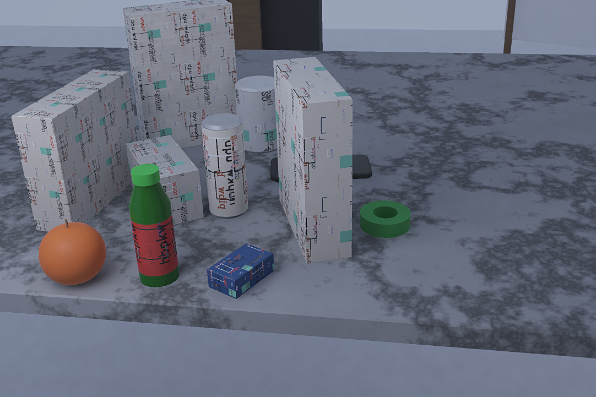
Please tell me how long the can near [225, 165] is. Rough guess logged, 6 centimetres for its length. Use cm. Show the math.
Depth ≈ 91.9 cm
Opposite edges: (221, 113), (228, 218)
Span in pixels = √((228 - 221)² + (218 - 113)²) = 105 px
Focal length ≈ 700 px
True span = depth · span in pixels / focal length = 91.9 · 105 / 700 = 13.8 cm
